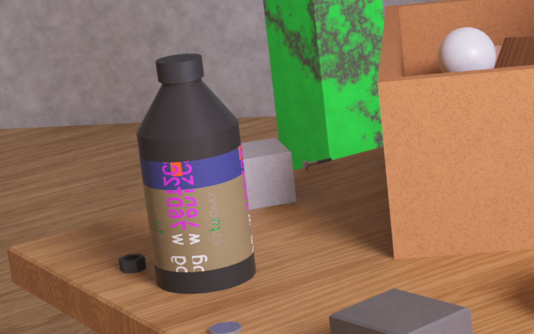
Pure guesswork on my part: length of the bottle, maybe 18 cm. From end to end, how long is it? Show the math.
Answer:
Distance from the camera ≈ 99.1 cm
Endpoints: (177, 54), (208, 292)
Size in pixels = √((208 - 177)² + (292 - 54)²) = 240 px
Focal length ≈ 1530 px
Actual size = distance from the camera × size in pixels / focal length = 99.1 × 240 / 1530 = 15.5 cm
